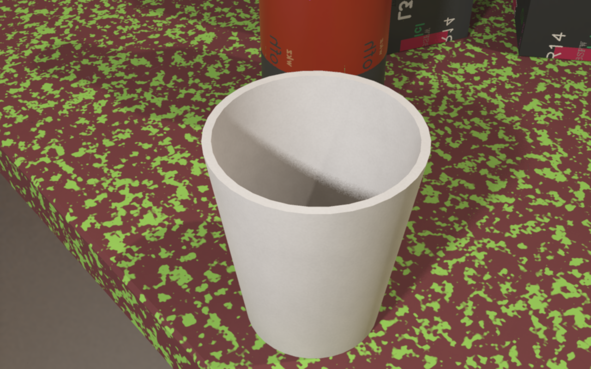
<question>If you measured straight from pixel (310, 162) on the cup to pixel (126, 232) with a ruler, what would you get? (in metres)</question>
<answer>They're about 0.092 meters apart.</answer>
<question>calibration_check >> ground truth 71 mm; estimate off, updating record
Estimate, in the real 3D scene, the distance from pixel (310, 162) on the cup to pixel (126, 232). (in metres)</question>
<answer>The answer is 0.071 meters.</answer>
